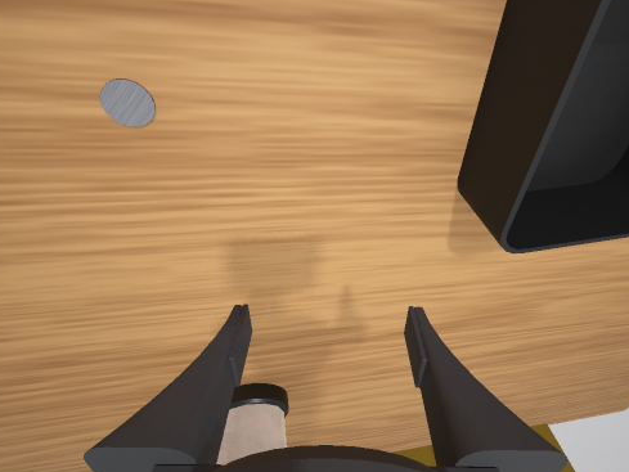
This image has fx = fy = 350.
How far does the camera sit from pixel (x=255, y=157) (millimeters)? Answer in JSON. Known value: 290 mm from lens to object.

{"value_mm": 290}

